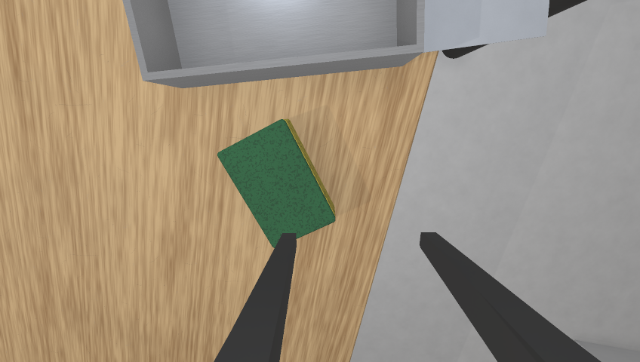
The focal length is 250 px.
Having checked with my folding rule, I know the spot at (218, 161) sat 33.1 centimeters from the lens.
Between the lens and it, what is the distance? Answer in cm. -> 33.1 cm.
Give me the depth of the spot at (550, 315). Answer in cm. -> That's 129.7 cm.
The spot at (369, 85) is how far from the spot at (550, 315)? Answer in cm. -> I get 173.3 cm.
